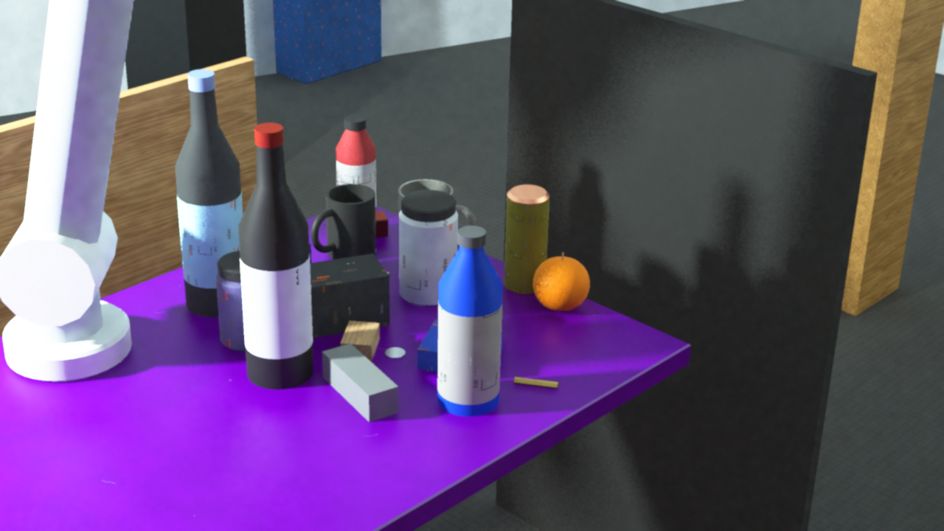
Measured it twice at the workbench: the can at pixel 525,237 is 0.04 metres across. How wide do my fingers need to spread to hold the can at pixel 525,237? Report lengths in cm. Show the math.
True size = 4.0 cm (given)
So the width is 4.0 cm.
